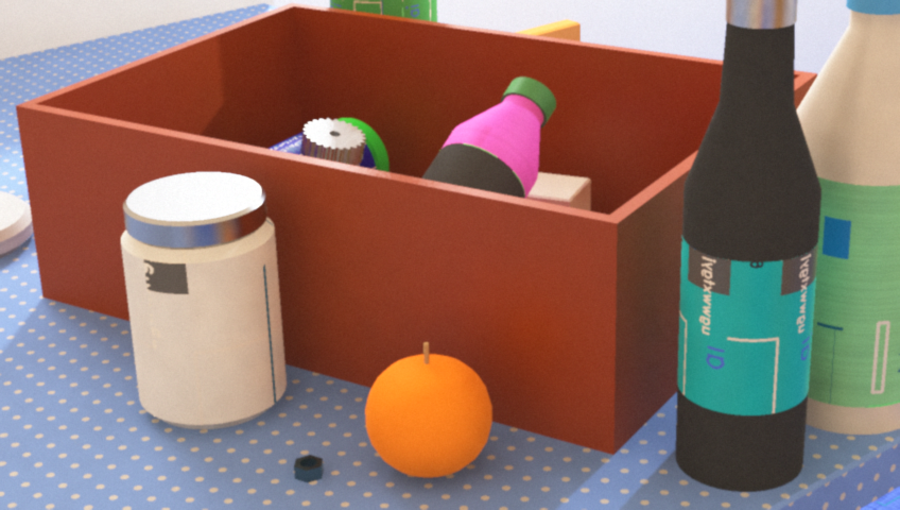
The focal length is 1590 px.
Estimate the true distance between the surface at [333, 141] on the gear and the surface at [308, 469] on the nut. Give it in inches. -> 11.4 in
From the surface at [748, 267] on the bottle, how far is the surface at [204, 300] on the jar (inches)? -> 10.2 in
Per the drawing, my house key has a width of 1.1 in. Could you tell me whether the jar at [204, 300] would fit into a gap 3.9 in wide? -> Yes
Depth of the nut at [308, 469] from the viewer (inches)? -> 29.4 in
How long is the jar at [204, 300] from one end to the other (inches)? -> 5.1 in
